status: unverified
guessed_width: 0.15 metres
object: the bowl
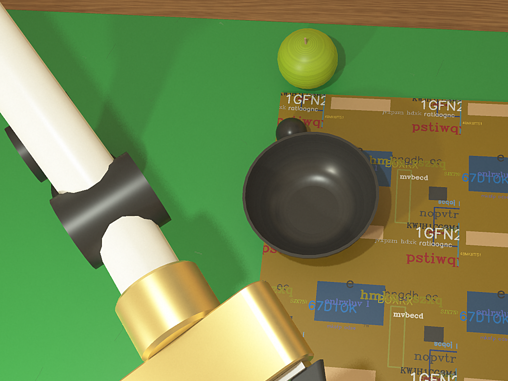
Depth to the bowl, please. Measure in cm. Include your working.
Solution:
Physical span ≈ 13.9 cm
Endpoints: (264, 241), (357, 148)
Apparent span = √((357 − 264)² + (241 − 148)²) = 132 px
Focal length ≈ 850 px
Depth = focal length × physical span ÷ apparent span = 850 × 13.9 ÷ 132 = 89.5 cm
